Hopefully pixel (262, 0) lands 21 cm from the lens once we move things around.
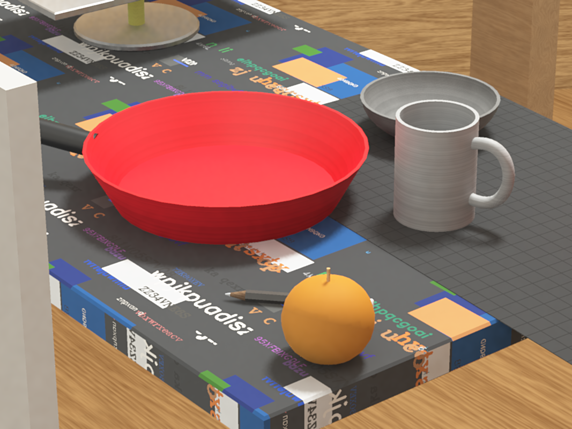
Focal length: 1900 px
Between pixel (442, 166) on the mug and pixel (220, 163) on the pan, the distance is 23 cm.
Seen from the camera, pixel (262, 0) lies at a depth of 397 cm.
